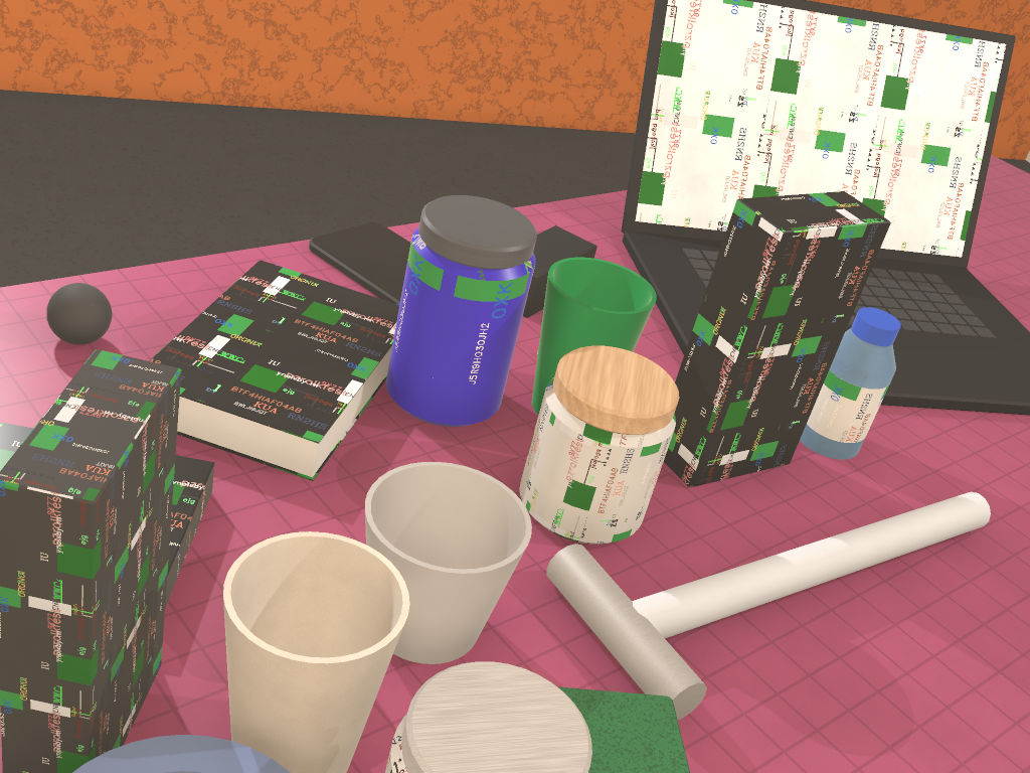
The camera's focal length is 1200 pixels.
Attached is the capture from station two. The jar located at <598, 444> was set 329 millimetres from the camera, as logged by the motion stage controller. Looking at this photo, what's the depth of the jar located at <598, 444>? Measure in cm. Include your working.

Distance ≈ 32.9 cm (from the question)
There's nothing to calculate: the depth is 32.9 cm.
